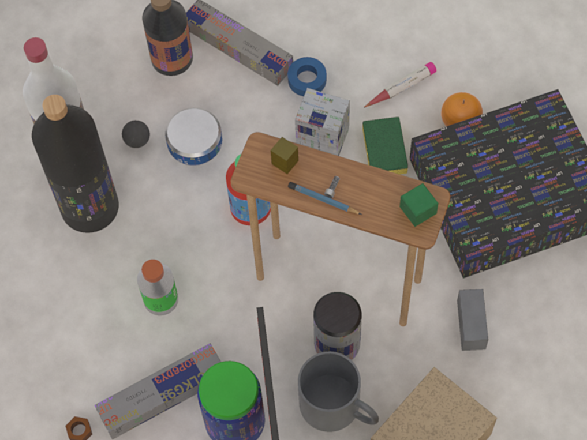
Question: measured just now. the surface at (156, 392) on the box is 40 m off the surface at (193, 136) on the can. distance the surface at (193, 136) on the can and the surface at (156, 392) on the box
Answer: It looks closer to 40 centimetres, so I'd double-check that 40 m.

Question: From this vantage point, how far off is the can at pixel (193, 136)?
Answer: Close to 220 centimetres.

